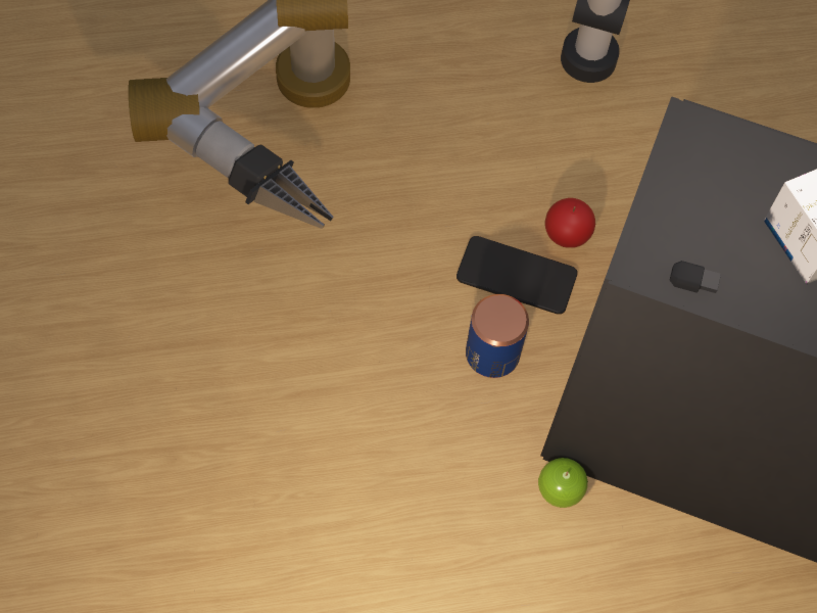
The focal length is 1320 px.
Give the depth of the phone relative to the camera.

1.83 m

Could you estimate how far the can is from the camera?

1.67 m

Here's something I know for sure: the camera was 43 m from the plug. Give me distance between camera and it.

43 m can't be right. It looks like about 1.26 m.

